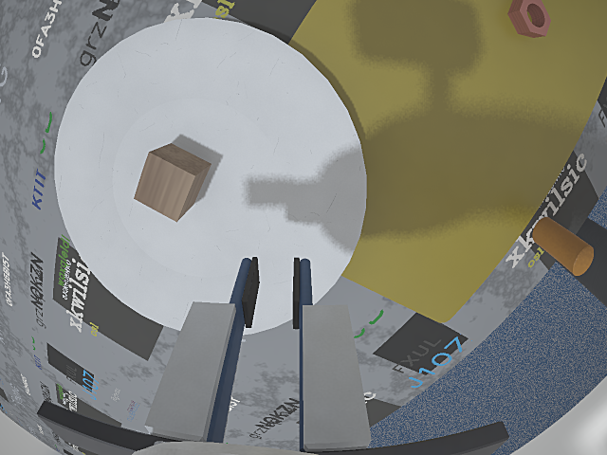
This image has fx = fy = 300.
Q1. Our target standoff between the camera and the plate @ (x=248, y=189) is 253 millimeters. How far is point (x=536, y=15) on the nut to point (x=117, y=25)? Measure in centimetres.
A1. 27

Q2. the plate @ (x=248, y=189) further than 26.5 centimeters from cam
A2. no

